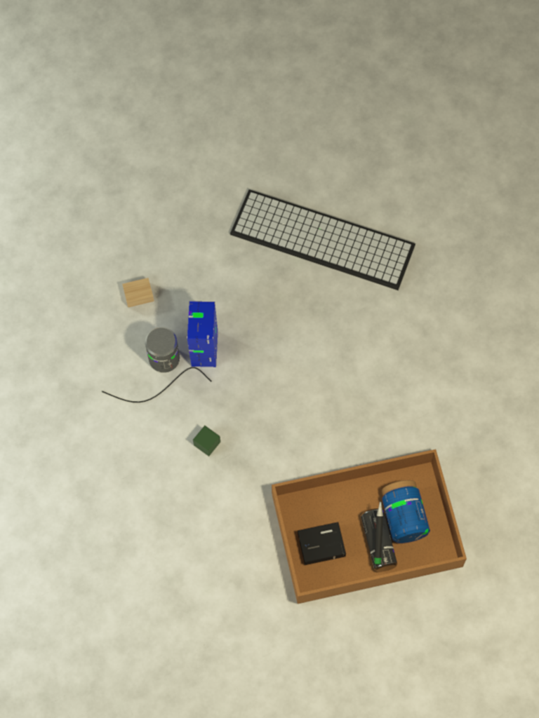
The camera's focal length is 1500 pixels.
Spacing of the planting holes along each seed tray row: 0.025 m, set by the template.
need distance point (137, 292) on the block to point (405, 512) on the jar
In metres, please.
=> 0.84 m
